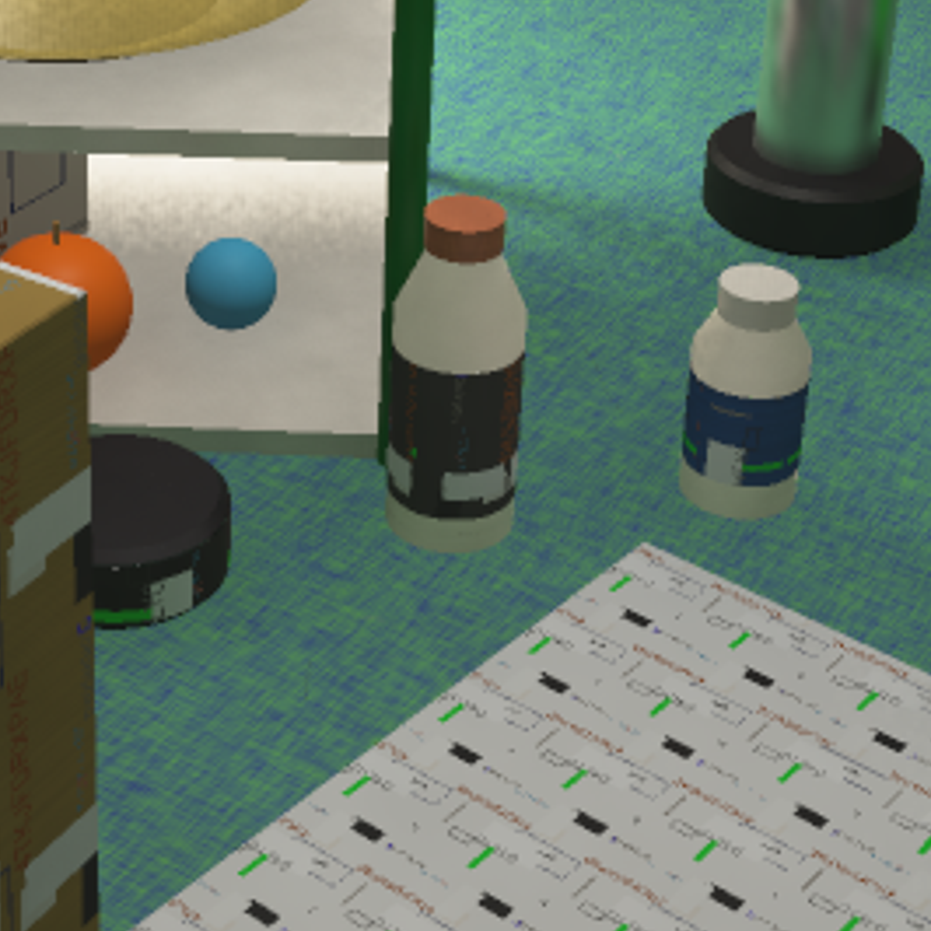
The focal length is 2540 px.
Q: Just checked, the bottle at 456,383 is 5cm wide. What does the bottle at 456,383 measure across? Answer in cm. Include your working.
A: True size ≈ 5.0 cm (given)
Answer: 5.0 cm
